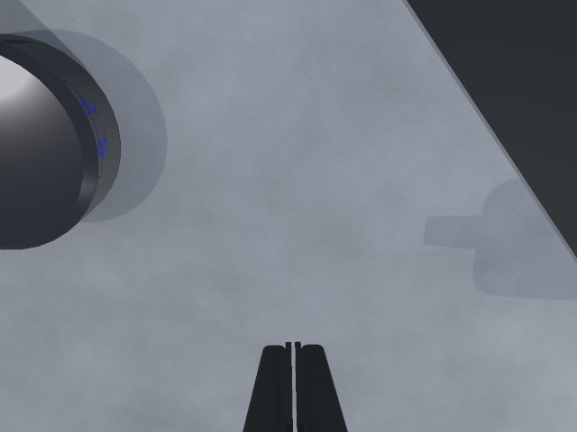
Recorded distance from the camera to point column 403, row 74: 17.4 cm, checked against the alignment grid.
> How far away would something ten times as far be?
174 cm
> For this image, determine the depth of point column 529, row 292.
20.8 cm
